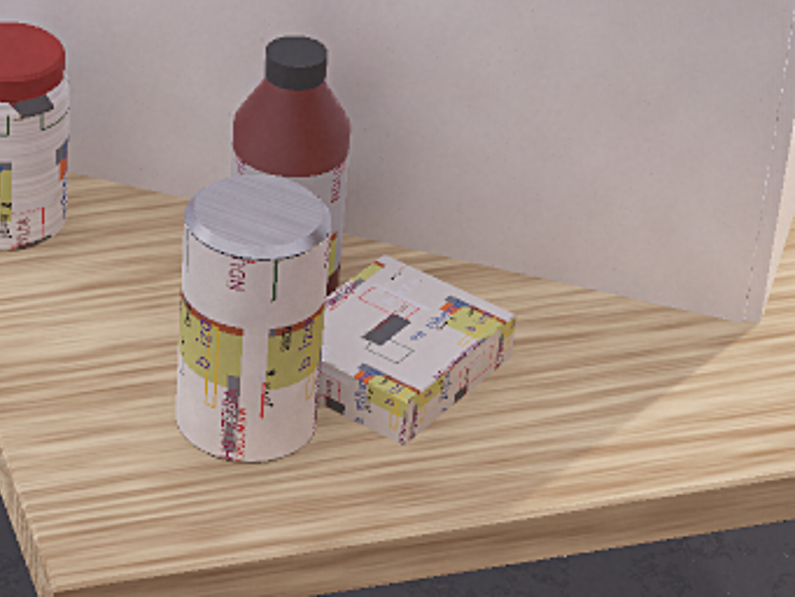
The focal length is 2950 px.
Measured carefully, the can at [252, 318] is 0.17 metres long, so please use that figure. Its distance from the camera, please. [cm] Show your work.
Real size = 17.0 cm (as stated)
Edge pixels: (243, 463), (260, 176)
Apparent size = √((260 − 243)² + (463 − 176)²) = 288 px
Depth = focal length × real size ÷ apparent size = 2950 × 17.0 ÷ 288 = 174.1 cm
